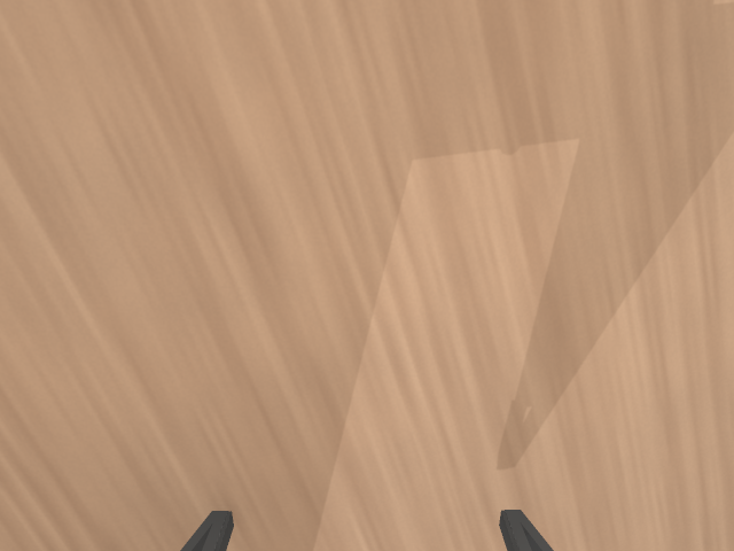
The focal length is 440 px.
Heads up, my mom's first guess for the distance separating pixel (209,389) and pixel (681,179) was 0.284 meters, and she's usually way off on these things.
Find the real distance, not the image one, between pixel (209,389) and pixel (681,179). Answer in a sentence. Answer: That's roughly 0.124 meters.
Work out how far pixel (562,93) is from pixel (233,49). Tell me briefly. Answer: Approximately 0.071 meters.
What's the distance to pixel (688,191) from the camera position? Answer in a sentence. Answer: The depth is 0.106 meters.
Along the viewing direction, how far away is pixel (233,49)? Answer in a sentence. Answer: Pixel (233,49) sits about 0.087 meters away.
